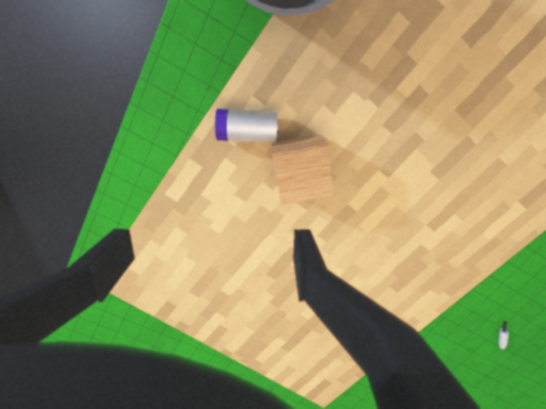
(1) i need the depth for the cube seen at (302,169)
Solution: About 9.5 inches.
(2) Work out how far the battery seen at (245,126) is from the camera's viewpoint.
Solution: About 9.6 inches.
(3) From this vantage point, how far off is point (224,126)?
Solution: About 9.6 inches.
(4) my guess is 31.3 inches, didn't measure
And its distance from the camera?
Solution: About 9.6 inches.
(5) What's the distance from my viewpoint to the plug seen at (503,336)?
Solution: About 14.1 inches.
